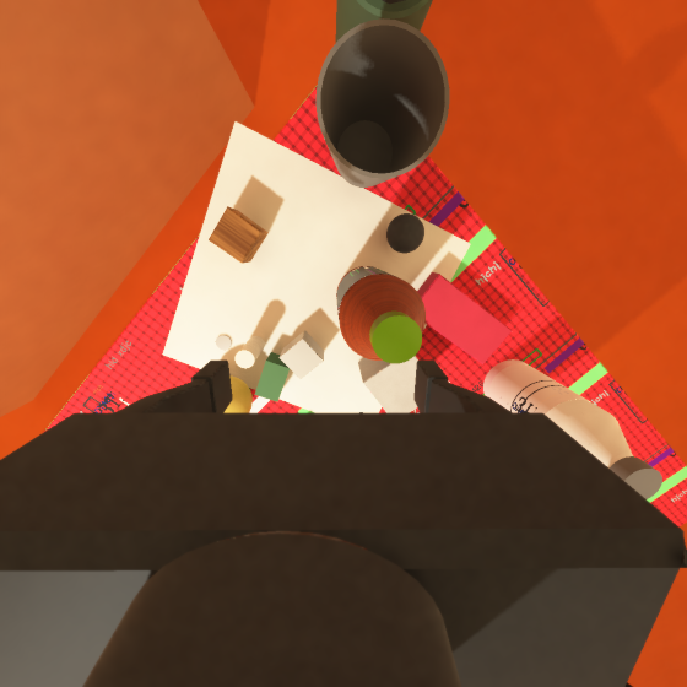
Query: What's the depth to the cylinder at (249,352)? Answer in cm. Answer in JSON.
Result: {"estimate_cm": 31.1}
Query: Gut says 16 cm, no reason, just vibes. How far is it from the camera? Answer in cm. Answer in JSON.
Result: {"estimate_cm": 31.1}
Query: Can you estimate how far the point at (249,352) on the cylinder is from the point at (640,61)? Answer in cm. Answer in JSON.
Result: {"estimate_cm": 151.2}
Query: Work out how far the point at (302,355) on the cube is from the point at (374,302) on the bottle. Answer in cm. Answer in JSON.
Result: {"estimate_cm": 14.7}
